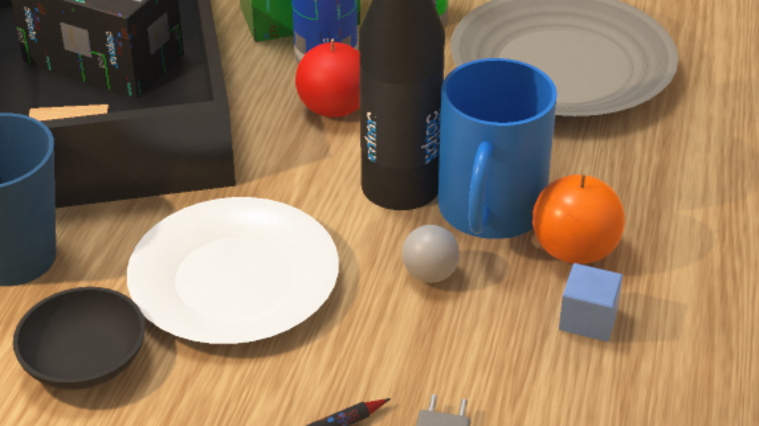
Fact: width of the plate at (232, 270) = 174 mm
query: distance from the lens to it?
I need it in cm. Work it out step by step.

True span ~ 17.4 cm, as given
Endpoints: (127, 270), (337, 270)
Span in pixels = 337 - 127 = 210 px
Focal length ~ 1350 px
Depth = focal length * true span / span in pixels = 1350 * 17.4 / 210 = 111.9 cm
